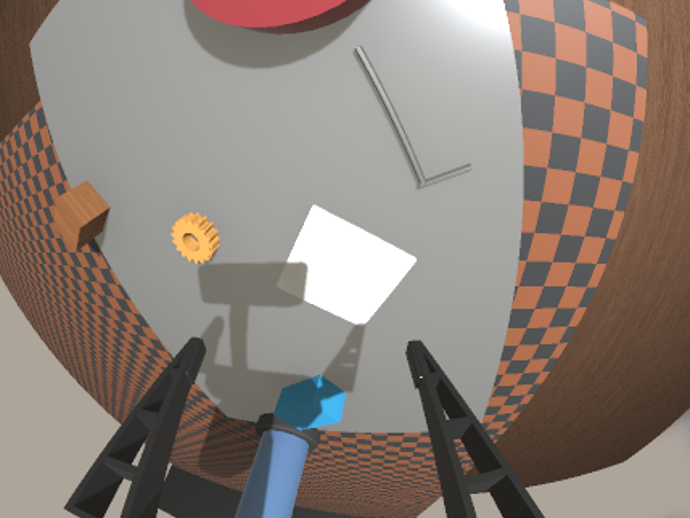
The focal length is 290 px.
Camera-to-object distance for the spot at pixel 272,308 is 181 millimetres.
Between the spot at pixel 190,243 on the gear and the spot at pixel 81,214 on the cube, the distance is 86 millimetres.
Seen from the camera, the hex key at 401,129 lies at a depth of 110 millimetres.
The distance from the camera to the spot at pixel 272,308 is 181 millimetres.
